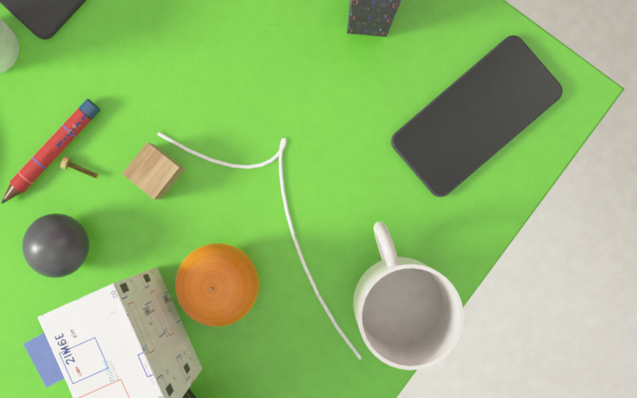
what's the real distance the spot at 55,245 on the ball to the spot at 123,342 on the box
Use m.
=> A straight line from the spot at 55,245 on the ball to the spot at 123,342 on the box would be 0.152 m long.
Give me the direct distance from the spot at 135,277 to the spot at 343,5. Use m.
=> A string stretched from the spot at 135,277 to the spot at 343,5 would measure 0.31 m.
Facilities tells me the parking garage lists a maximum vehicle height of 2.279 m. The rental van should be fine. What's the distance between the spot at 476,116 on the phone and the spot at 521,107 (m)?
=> The straight-line distance between the spot at 476,116 on the phone and the spot at 521,107 is 0.041 m.
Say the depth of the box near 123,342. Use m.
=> The range from the camera to the box near 123,342 is 0.613 m.
